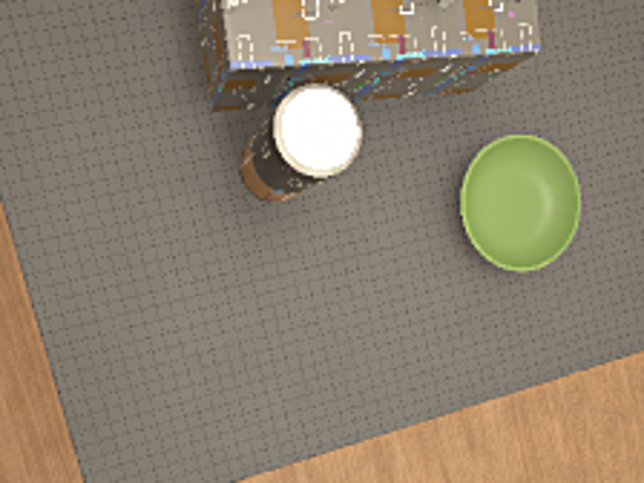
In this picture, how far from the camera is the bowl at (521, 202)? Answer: about 57.4 centimeters
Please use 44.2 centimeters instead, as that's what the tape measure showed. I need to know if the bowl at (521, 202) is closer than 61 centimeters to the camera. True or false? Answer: true
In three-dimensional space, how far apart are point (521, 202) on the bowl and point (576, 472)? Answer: about 75.6 centimeters
